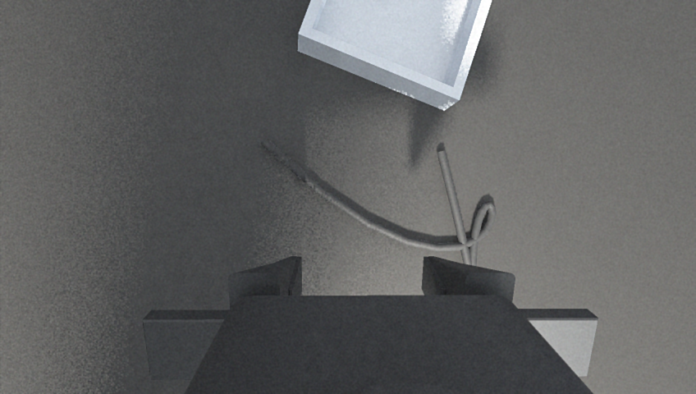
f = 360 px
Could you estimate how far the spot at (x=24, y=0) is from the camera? 18.1 centimeters
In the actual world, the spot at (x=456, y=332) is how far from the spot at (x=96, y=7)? 22.4 centimeters
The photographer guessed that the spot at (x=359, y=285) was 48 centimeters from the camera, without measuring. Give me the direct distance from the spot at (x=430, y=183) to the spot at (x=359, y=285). 7 centimeters
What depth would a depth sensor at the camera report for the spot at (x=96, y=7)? 18.6 centimeters
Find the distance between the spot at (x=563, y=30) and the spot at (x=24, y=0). 29.8 centimeters
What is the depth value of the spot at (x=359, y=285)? 20 centimeters
